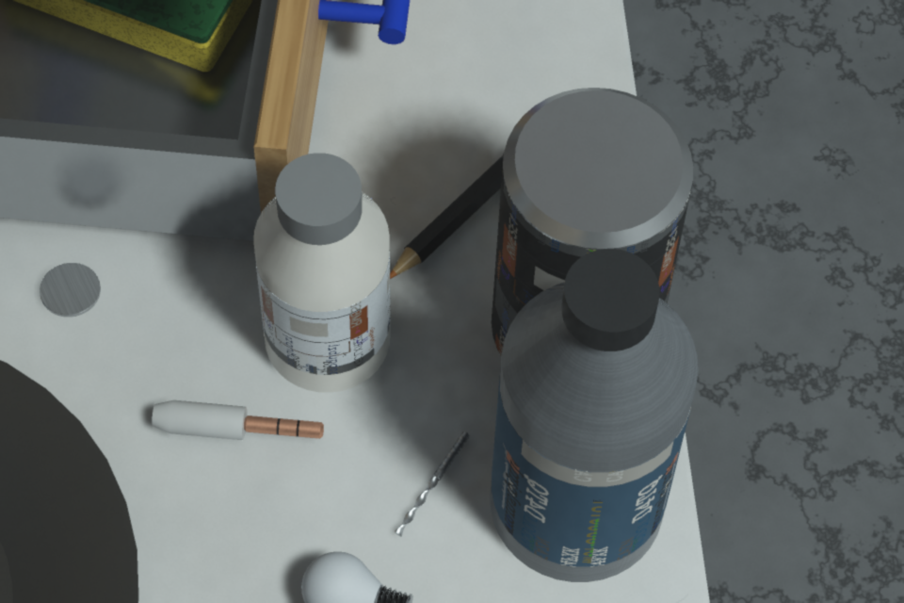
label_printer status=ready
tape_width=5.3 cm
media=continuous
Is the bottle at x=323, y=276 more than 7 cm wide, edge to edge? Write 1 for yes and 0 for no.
0
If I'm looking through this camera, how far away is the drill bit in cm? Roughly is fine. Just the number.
85
